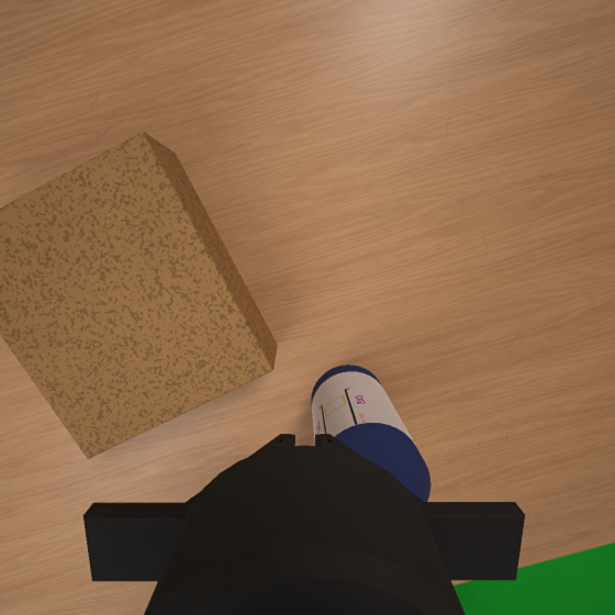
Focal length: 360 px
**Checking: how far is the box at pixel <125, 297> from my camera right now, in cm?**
21.8 centimeters

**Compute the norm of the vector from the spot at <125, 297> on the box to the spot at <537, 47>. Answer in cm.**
32.2 centimeters

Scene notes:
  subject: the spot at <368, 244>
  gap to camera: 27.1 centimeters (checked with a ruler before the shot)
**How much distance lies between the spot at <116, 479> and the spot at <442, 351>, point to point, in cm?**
29.2 centimeters

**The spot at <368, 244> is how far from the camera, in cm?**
27.1 centimeters

